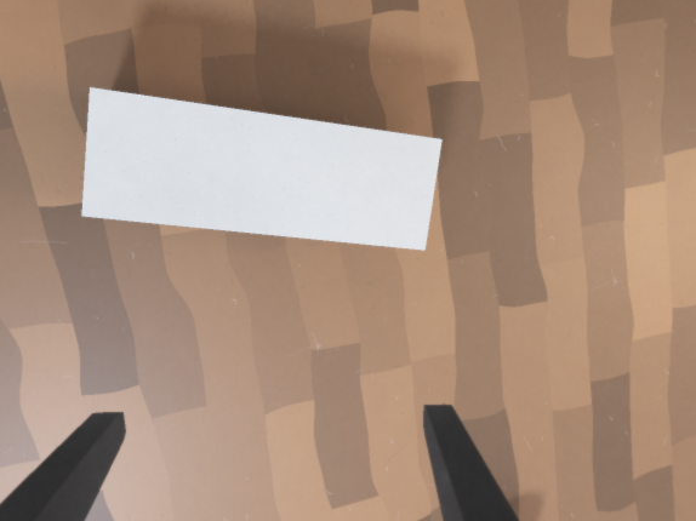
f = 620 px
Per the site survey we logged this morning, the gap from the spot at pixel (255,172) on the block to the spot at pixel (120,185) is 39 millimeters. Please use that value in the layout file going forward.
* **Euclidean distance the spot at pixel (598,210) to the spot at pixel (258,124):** 151 millimeters
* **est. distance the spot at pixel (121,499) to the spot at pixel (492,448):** 153 millimeters
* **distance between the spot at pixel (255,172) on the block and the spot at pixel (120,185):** 39 millimeters
